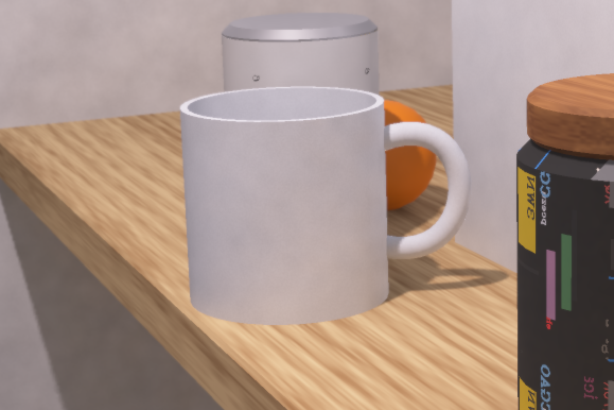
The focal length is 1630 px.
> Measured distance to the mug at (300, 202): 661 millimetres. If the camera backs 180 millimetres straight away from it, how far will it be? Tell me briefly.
That comes to 841 millimetres.
